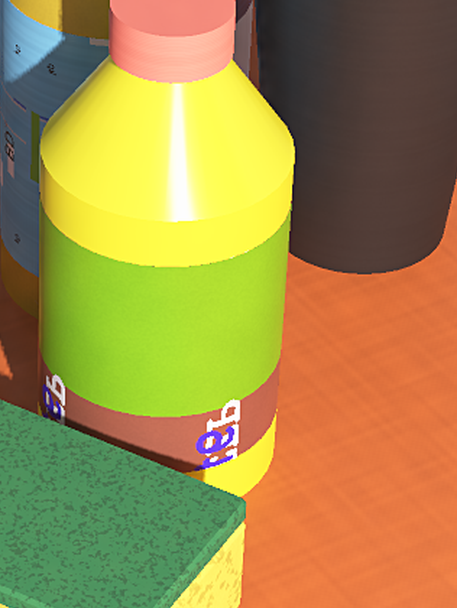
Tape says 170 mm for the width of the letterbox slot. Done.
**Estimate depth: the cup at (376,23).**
761 mm

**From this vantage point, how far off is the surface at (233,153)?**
684 mm

